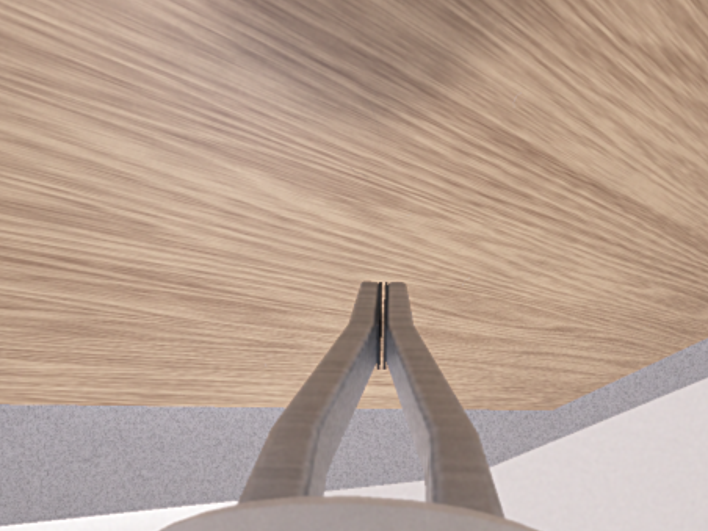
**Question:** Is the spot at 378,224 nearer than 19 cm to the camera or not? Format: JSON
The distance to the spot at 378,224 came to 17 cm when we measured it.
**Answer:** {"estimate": true}

